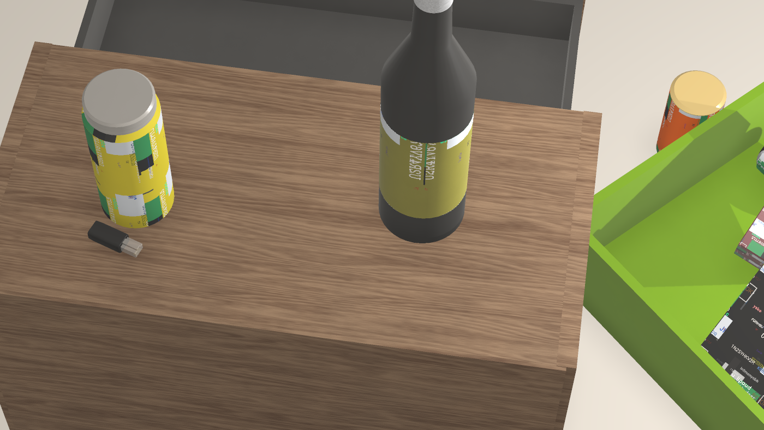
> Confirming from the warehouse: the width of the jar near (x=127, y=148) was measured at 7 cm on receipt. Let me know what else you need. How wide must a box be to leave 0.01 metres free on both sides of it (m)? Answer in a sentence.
Going by the figure you gave, it's 0.09 metres.
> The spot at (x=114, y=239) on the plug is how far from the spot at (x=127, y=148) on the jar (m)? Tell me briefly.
0.13 metres
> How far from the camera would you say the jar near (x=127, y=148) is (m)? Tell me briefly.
1.59 metres.
